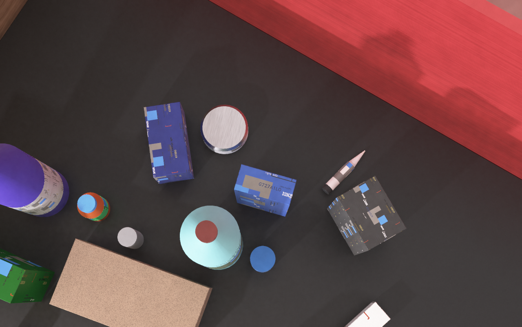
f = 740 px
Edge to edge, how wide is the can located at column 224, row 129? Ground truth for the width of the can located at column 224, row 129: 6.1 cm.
6.1 cm

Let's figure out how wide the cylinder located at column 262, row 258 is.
3 cm

